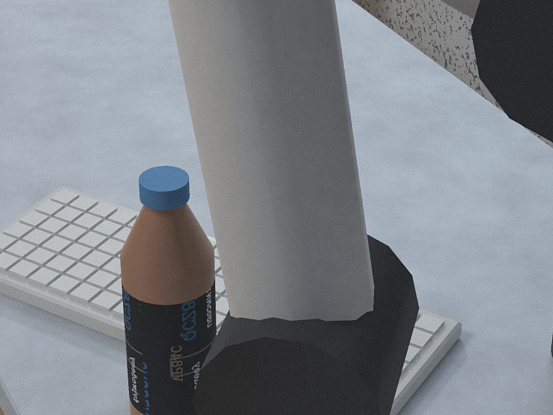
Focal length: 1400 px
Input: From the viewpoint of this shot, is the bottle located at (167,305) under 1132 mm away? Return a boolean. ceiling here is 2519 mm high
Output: True
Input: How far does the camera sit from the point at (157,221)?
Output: 835 mm
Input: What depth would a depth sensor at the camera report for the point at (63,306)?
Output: 1006 mm
